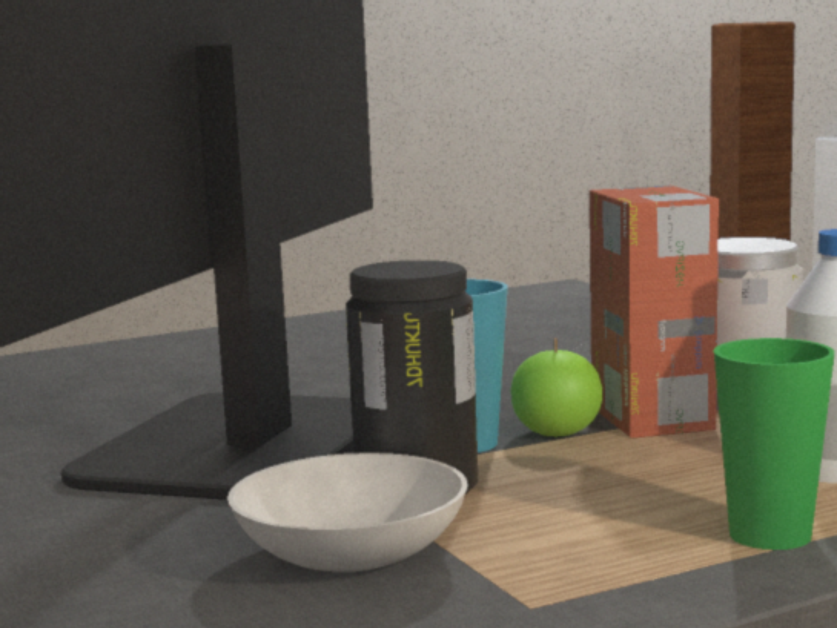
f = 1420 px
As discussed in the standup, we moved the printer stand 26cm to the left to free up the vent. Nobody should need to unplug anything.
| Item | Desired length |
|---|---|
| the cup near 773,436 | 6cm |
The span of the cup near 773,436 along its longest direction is 12cm.
